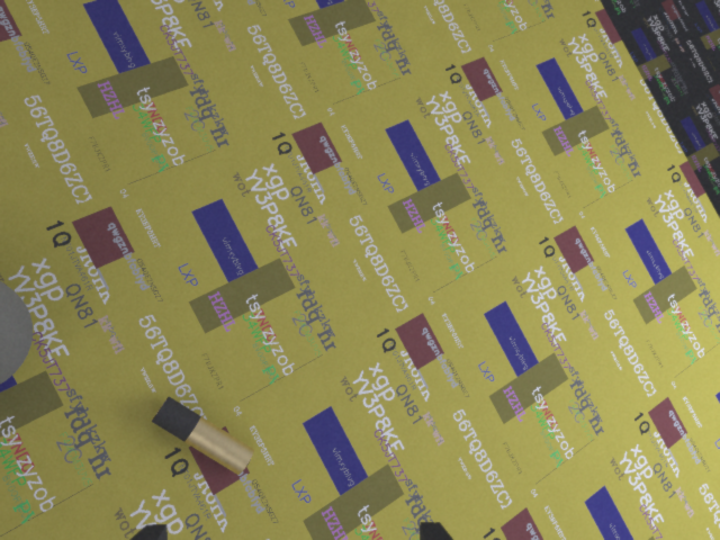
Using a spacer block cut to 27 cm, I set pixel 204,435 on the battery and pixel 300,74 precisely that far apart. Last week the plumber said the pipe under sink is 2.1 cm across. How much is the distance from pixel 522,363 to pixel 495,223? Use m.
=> 0.113
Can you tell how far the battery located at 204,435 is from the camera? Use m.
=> 0.377
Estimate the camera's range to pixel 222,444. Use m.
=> 0.38
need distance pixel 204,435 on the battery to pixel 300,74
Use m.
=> 0.27
